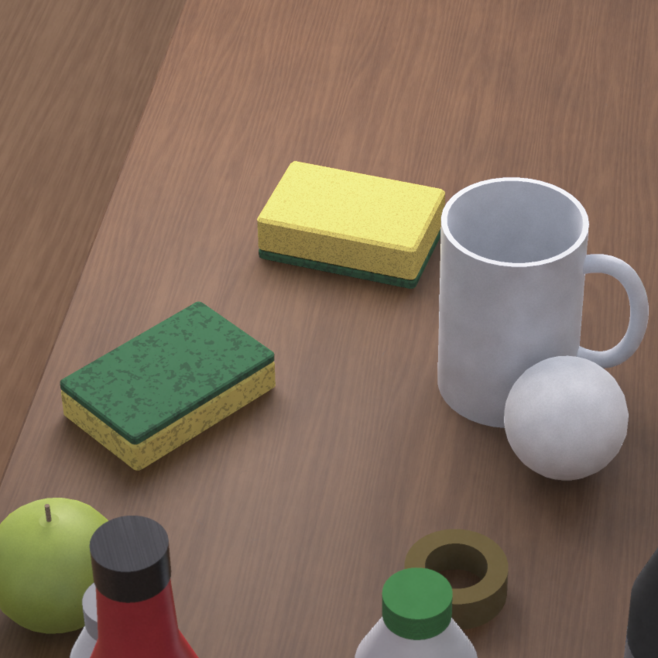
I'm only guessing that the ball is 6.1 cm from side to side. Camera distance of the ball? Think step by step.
Actual size ≈ 6.6 cm
Edge pixels: (504, 418), (628, 418)
Size in pixels = 628 − 504 = 124 px
Focal length ≈ 2220 px
Distance from the camera = focal length × actual size / size in pixels = 2220 × 6.6 / 124 = 118.2 cm
